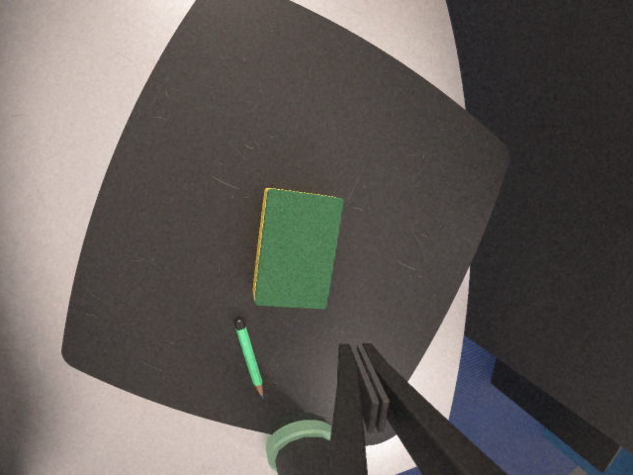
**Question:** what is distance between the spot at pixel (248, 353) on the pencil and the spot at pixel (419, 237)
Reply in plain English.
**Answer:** Between the spot at pixel (248, 353) on the pencil and the spot at pixel (419, 237), the distance is 205 millimetres.

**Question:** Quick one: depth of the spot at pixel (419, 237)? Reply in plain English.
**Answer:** Measured from the camera, the spot at pixel (419, 237) is 317 millimetres away.

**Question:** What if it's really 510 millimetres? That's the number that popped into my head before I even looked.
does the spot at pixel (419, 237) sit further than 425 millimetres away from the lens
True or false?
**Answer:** false

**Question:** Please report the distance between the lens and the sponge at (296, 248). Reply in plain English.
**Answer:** The range from the camera to the sponge at (296, 248) is 254 millimetres.

